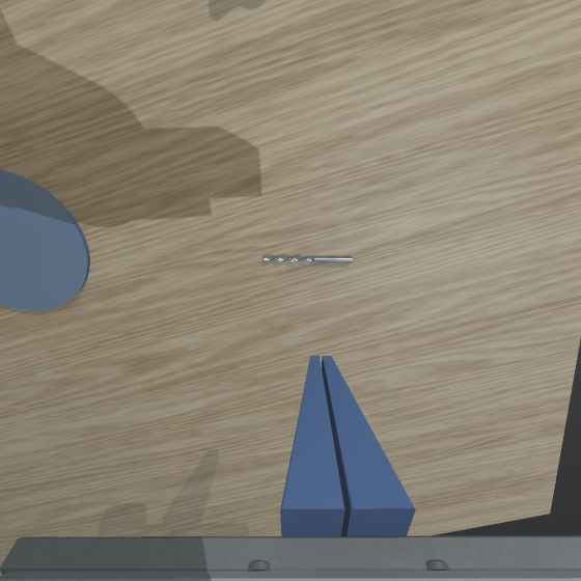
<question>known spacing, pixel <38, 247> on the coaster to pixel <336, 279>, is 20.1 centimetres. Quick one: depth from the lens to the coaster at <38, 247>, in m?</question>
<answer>0.216</answer>
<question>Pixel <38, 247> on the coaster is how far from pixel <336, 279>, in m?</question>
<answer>0.201</answer>
